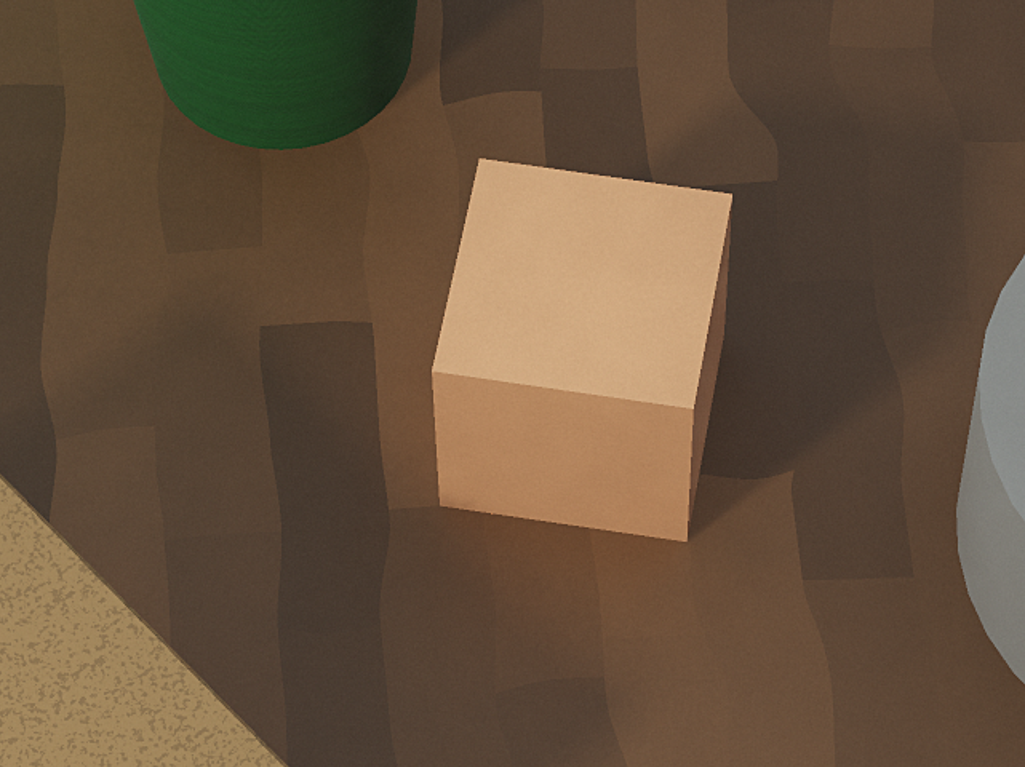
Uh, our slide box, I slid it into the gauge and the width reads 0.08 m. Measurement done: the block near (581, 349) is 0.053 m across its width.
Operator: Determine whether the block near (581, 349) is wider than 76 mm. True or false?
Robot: False
